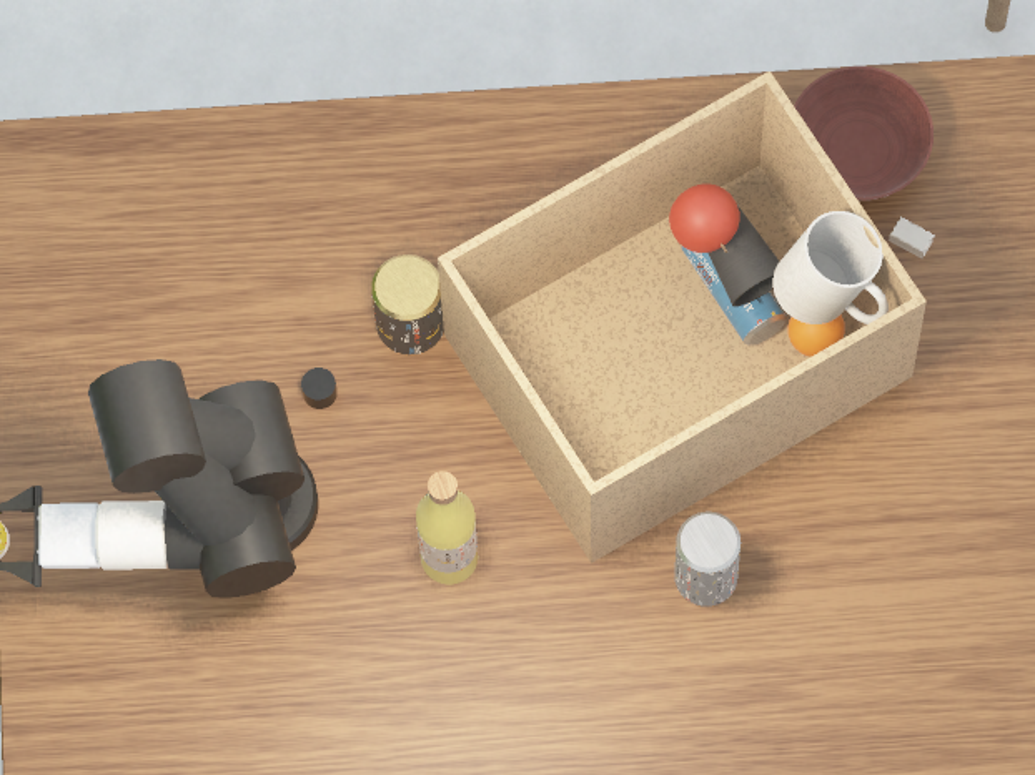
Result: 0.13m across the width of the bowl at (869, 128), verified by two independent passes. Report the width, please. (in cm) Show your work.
Physical size: about 13.0 cm (from the question)
No estimate is needed, so the answer is 13.0 cm.
